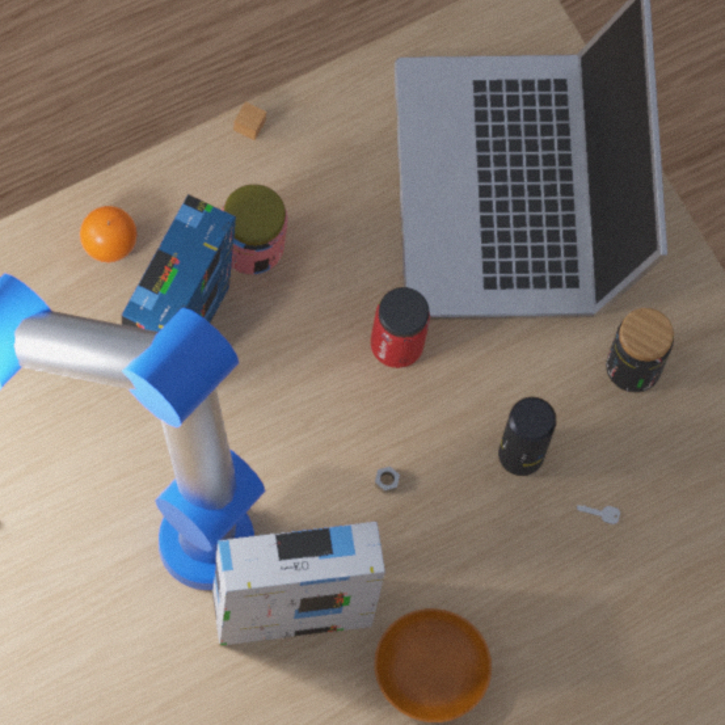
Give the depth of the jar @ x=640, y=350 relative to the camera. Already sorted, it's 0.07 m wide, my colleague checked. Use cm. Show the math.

Physical span = 7.0 cm, as given
Edges: (614, 340), (666, 359)
Apparent span = √((666 - 614)² + (359 - 340)²) = 55 px
Focal length ≈ 3910 px
Distance from the camera = focal length · physical span / apparent span = 3910 · 7.0 / 55 = 497.6 cm
